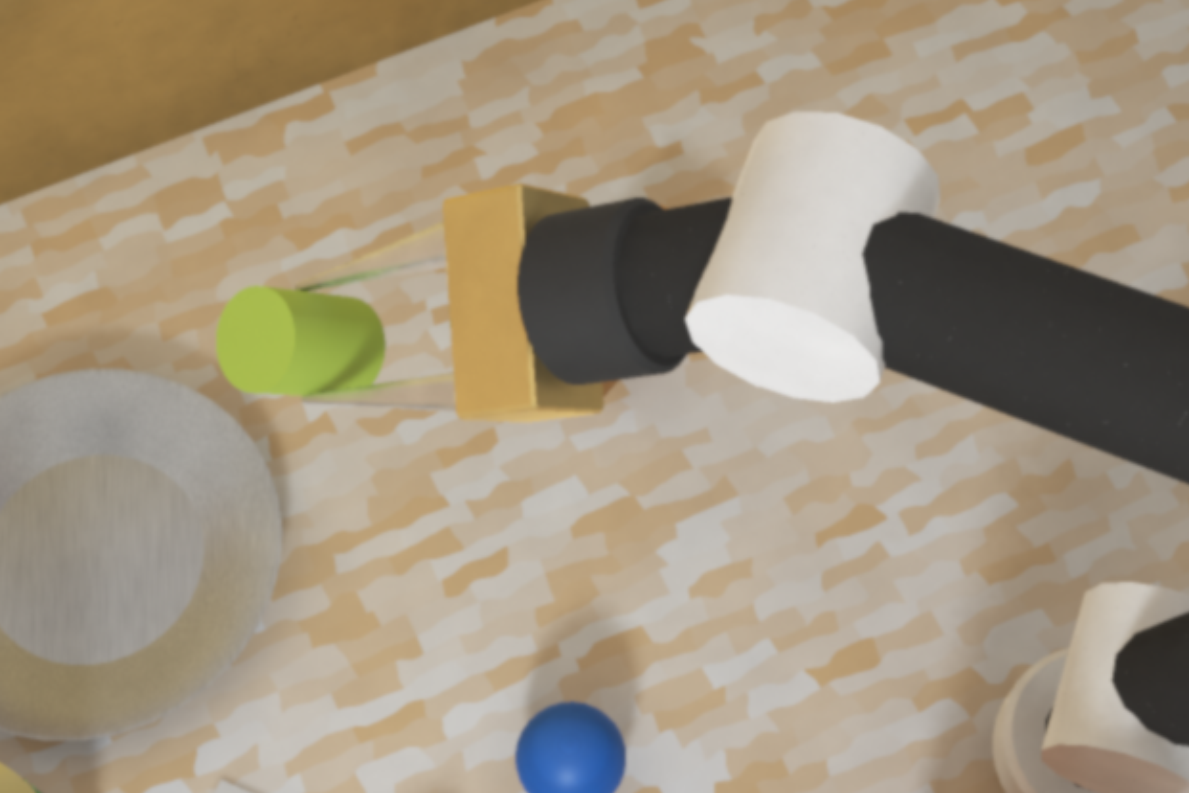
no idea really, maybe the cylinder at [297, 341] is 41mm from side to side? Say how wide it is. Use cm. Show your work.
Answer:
Depth ≈ 84.4 cm
Opposite edges: (297, 393), (303, 292)
Apparent size = √((303 - 297)² + (393 - 292)²) = 101 px
Focal length ≈ 1910 px
Real size = depth · apparent size / focal length = 84.4 · 101 / 1910 = 4.5 cm
